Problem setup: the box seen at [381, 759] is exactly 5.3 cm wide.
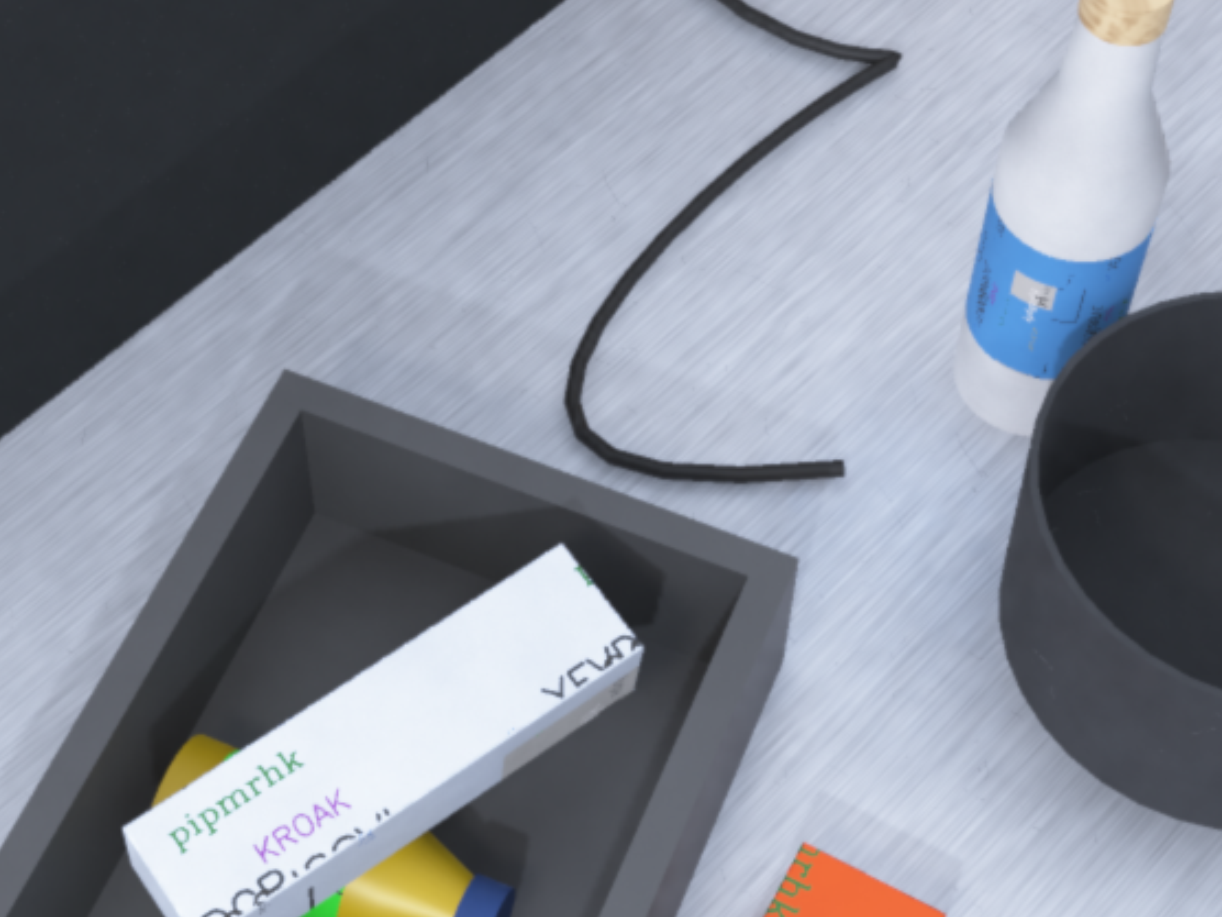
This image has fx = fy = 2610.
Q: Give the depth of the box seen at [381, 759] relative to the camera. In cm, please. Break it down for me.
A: Actual size = 5.3 cm (your figure)
Opposite edges: (341, 687), (432, 825)
Apparent size = sqrt((432 - 341)**2 + (825 - 687)**2) = 165 px
Distance = focal length * actual size / apparent size = 2610 * 5.3 / 165 = 83.8 cm
